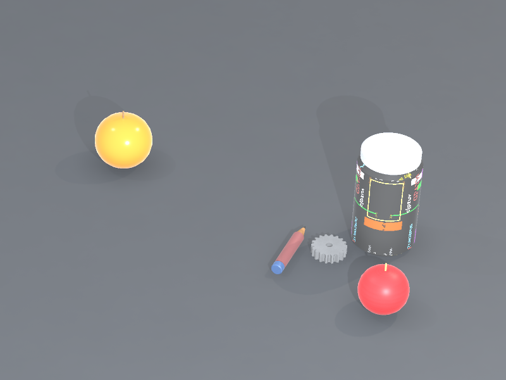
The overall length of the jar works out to 0.5 ft.
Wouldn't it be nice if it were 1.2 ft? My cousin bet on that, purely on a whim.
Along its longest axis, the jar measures 0.5 ft.
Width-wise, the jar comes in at 0.3 ft.
